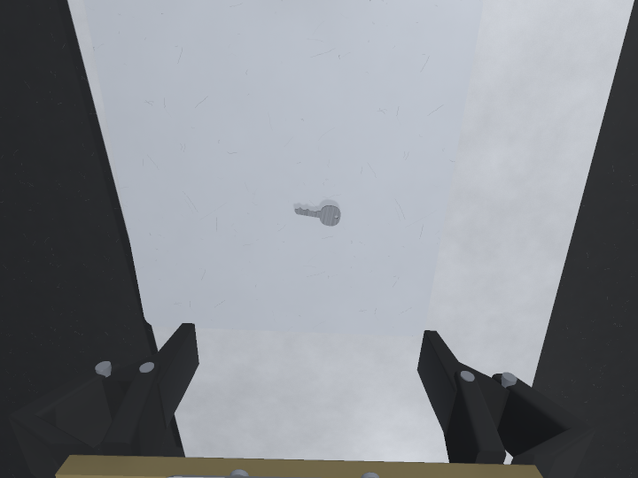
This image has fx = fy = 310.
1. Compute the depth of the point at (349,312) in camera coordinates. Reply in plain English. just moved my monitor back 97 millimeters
The depth is 400 millimeters.
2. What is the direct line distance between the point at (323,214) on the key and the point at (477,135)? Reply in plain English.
180 millimeters or so.
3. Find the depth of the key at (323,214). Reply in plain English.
352 millimeters.
